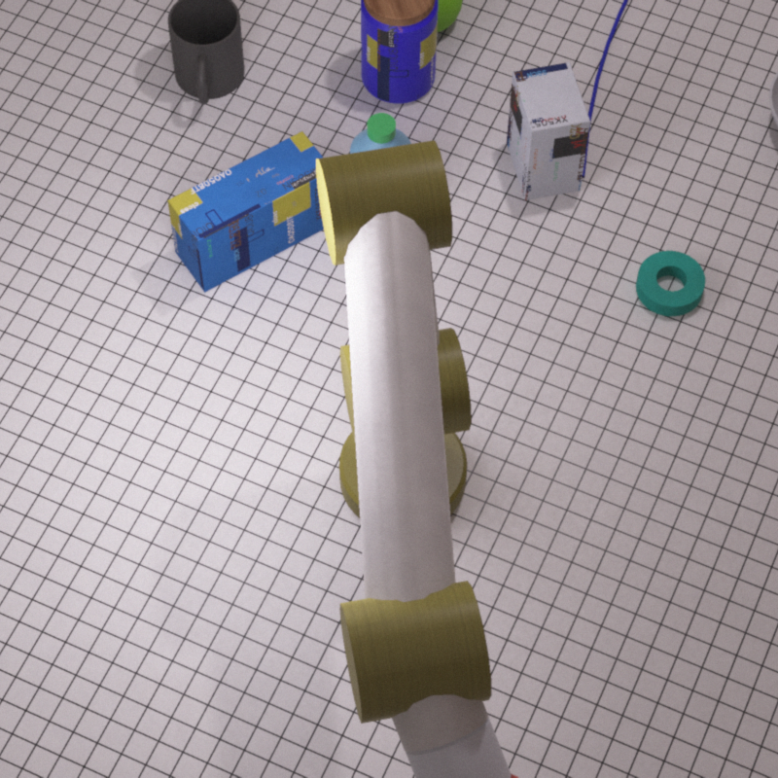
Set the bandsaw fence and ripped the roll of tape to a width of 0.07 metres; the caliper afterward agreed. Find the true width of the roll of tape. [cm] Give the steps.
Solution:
Physical size = 7.0 cm (as stated)
So the width is 7.0 cm.
